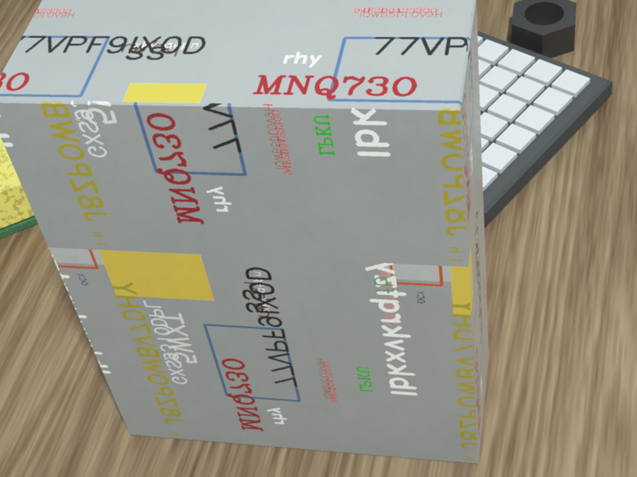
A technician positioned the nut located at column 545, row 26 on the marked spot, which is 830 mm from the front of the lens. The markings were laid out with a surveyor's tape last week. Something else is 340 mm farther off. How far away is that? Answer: 1170 mm
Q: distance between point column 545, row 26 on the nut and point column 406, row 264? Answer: ~379 mm
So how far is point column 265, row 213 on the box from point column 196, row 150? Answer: ~43 mm
